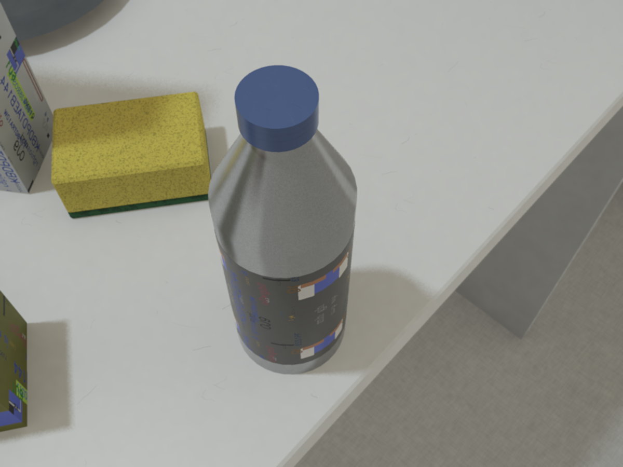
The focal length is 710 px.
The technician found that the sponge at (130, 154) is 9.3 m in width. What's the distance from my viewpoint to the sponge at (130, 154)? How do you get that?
9.3 m can't be right, so I'll go by the picture.
Actual size ≈ 9.3 cm
Edges: (52, 165), (207, 145)
Apparent size = √((207 - 52)² + (165 - 145)²) = 156 px
Depth = focal length × actual size / apparent size = 710 × 9.3 / 156 = 42.3 cm
